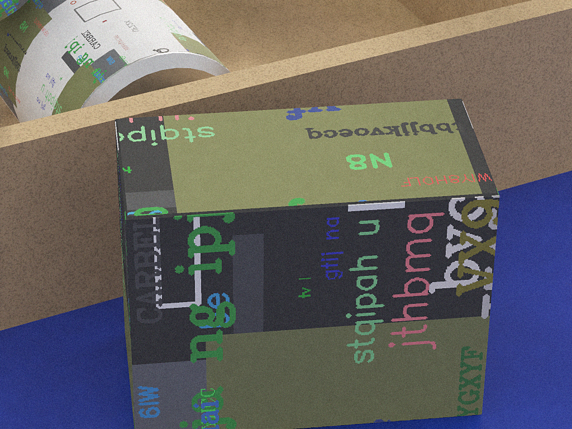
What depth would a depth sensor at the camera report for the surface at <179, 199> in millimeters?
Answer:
612 mm
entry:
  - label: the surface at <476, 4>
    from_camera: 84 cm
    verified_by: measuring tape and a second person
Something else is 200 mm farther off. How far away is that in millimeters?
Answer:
1040 mm
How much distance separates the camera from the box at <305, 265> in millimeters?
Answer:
622 mm
